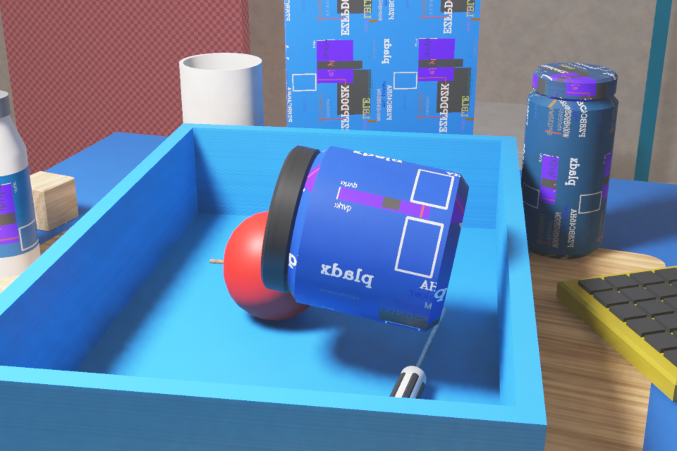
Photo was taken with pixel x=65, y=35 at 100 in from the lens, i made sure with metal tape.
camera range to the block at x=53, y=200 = 27.1 in
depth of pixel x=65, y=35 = 100 in
